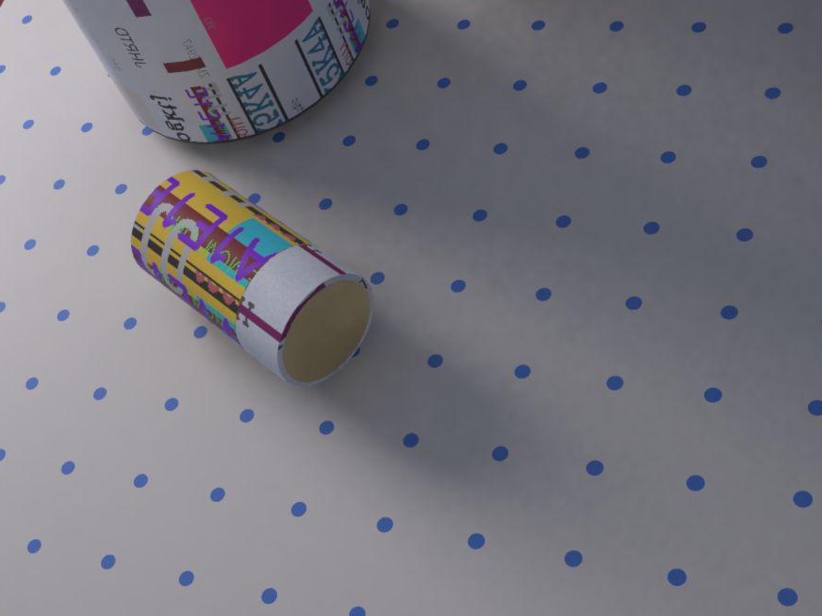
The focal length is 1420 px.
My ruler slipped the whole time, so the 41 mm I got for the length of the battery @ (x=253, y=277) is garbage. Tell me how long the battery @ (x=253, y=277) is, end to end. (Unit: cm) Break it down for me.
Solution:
Depth ≈ 29.8 cm
Opposite edges: (148, 197), (354, 352)
Size in the image = √((354 - 148)² + (352 - 197)²) = 258 px
True size = depth · size in the image / focal length = 29.8 · 258 / 1420 = 5.4 cm
